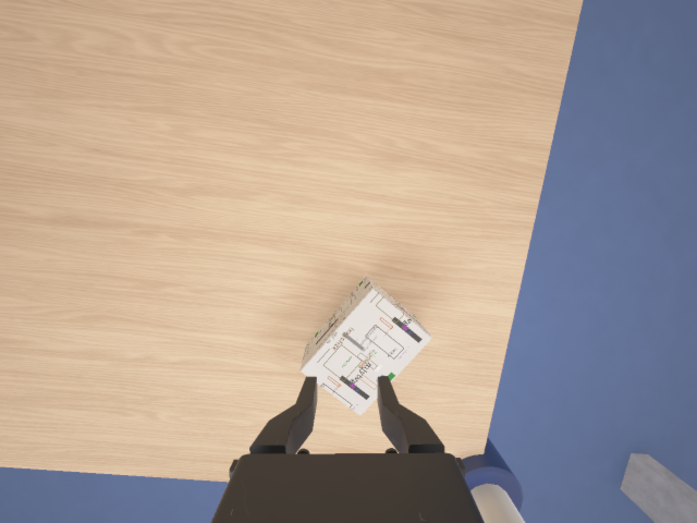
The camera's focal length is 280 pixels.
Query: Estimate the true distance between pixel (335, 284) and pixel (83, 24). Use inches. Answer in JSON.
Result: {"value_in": 12.8}
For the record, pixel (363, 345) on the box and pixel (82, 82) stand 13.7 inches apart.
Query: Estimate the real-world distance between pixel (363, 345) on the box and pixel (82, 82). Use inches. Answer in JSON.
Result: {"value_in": 13.7}
